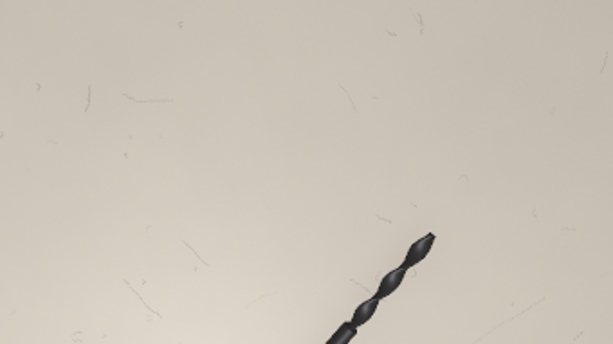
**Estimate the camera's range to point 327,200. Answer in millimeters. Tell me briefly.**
The camera is separated from point 327,200 by 202 mm.

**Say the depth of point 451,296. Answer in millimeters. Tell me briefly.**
Along the camera's viewing axis, point 451,296 is 208 mm out.

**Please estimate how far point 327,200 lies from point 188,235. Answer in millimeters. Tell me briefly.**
As the crow flies, point 327,200 to point 188,235 is 48 mm.

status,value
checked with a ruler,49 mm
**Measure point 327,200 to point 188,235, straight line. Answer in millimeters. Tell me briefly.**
The segment joining point 327,200 and point 188,235 has a length of 49 mm.

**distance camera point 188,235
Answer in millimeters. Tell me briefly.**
Point 188,235 is at a depth of 213 mm.

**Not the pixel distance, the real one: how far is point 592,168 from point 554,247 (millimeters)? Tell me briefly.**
Straight-line distance, point 592,168 to point 554,247: 27 mm.

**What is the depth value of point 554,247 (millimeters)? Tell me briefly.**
The distance from the camera to point 554,247 is 209 mm.

